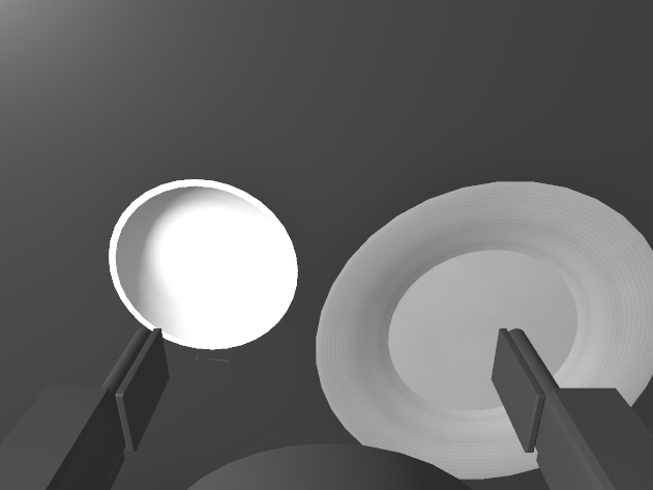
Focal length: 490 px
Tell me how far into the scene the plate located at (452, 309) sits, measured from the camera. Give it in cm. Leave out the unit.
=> 25
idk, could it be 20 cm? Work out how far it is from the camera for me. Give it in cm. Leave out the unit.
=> 25
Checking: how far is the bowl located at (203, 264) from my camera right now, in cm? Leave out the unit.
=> 23.9
